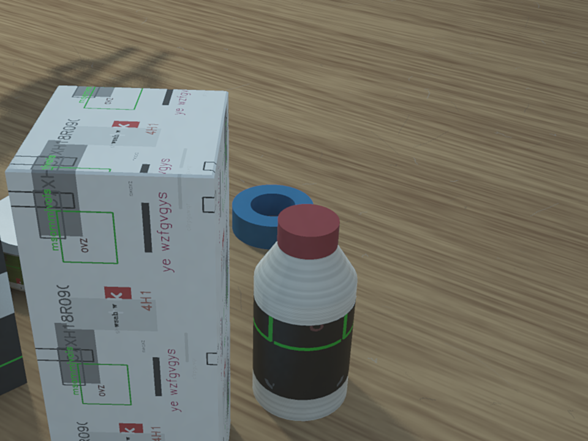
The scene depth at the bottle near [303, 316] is 39 cm.
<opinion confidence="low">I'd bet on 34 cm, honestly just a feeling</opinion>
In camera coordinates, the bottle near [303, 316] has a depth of 39 cm.
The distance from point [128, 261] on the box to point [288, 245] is 11.6 cm.
